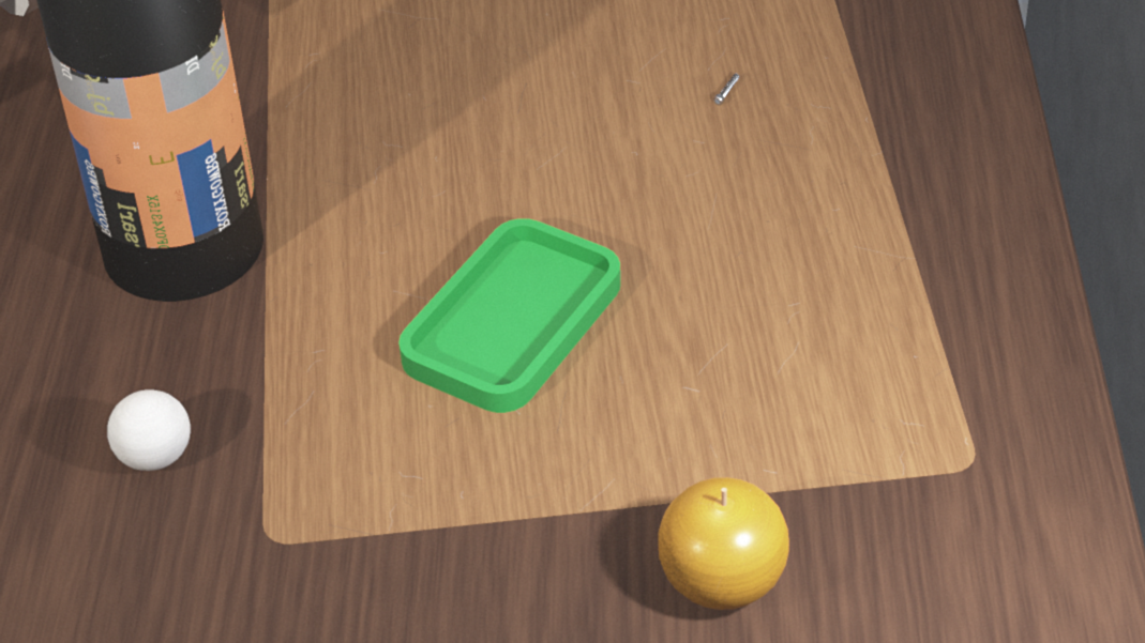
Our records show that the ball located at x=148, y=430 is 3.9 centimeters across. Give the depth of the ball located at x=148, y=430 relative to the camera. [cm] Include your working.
Real size = 3.9 cm (from the question)
Endpoints: (112, 412), (184, 448)
Size in pixels = sqrt((184 - 112)^2 + (448 - 412)^2) = 80 px
Focal length ≈ 2160 px
Distance = focal length * real size / size in pixels = 2160 * 3.9 / 80 = 105.3 cm
